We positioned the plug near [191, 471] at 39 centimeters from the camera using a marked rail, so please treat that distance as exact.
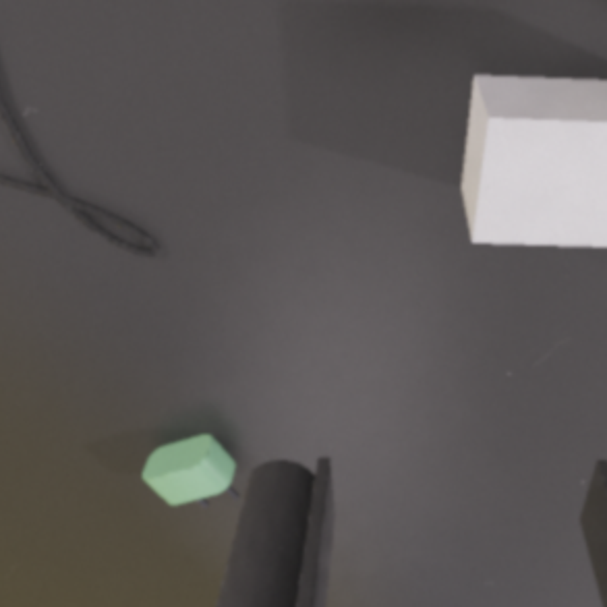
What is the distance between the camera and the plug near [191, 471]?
39 centimeters
